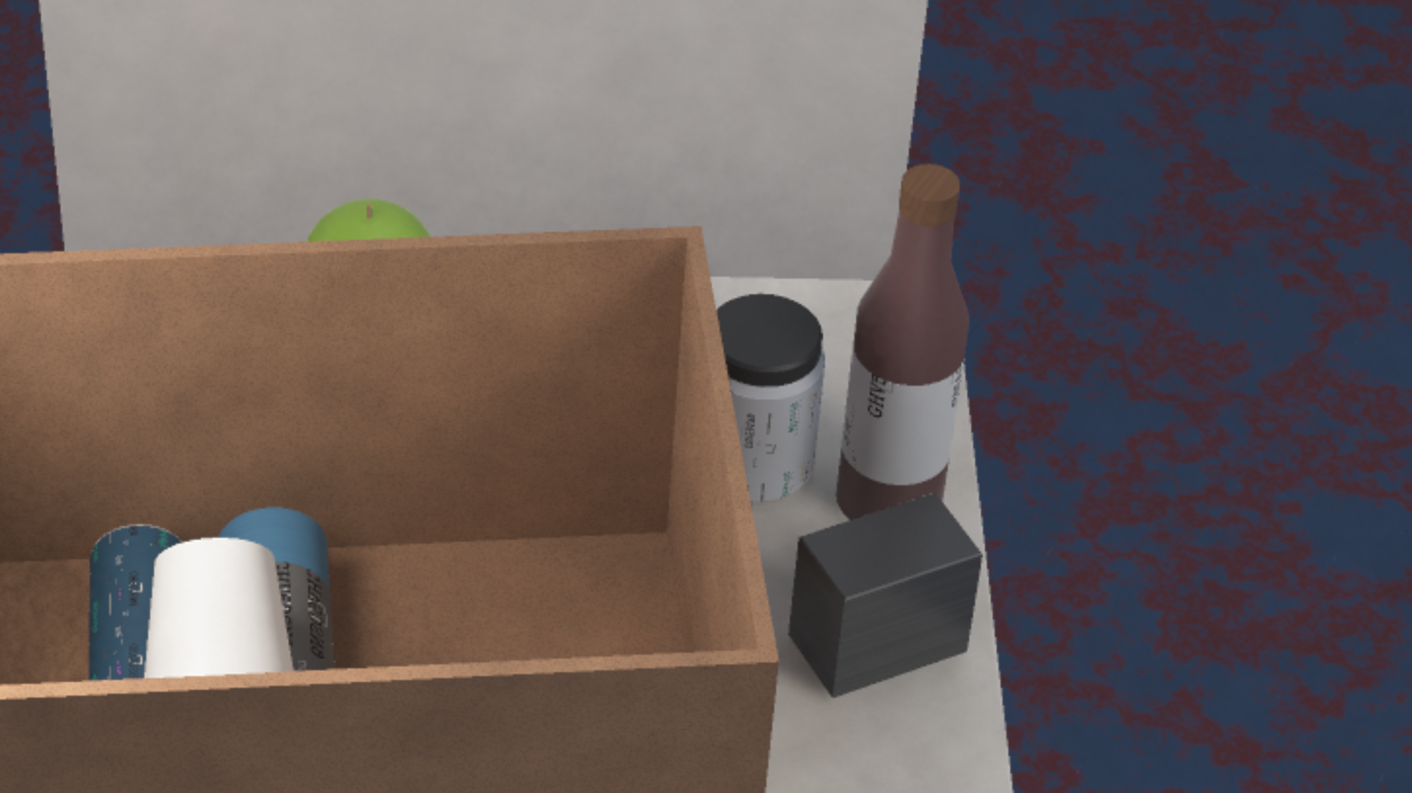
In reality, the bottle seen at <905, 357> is 0.06 meters wide.
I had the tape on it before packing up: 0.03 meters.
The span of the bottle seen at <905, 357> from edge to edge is 0.03 meters.
